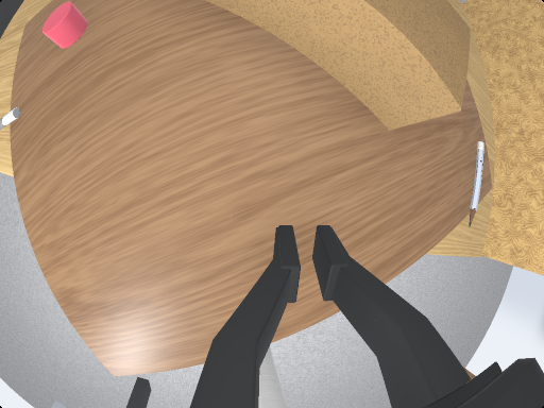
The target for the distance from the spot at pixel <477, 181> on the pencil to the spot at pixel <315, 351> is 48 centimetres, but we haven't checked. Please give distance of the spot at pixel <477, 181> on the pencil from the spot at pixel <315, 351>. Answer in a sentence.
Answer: A straight line from the spot at pixel <477, 181> on the pencil to the spot at pixel <315, 351> would be 122.3 centimetres long.
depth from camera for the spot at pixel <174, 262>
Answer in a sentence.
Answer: The distance between the lens and the spot at pixel <174, 262> is 11.8 centimetres.
